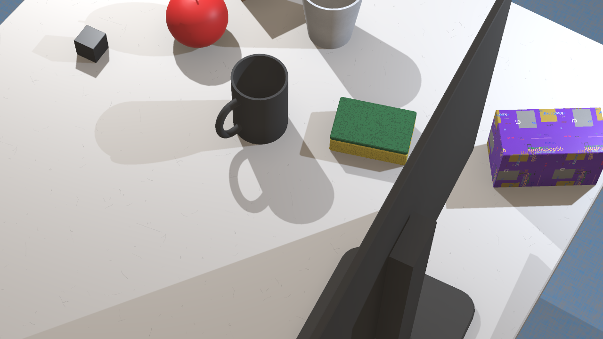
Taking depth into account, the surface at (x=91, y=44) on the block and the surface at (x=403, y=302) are 60.8 cm apart.
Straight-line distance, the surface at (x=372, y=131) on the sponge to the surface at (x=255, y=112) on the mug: 15.2 cm.
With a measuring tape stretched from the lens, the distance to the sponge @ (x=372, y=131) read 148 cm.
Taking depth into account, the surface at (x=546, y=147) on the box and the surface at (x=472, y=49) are 35.7 cm apart.
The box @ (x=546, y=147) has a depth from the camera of 141.8 cm.
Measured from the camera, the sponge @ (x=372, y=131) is 148 cm away.
